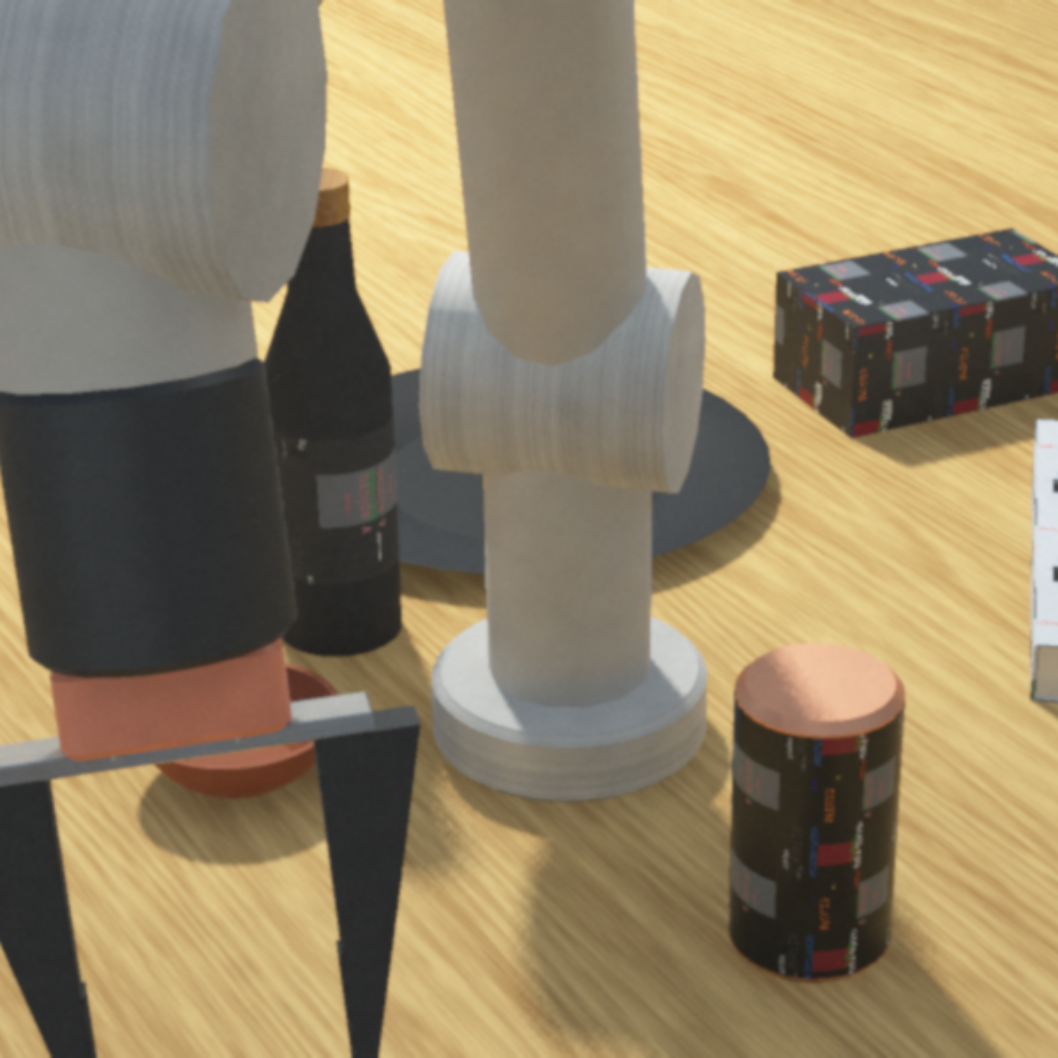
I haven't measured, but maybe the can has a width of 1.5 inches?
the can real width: 2.5 inches
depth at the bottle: 47.4 inches
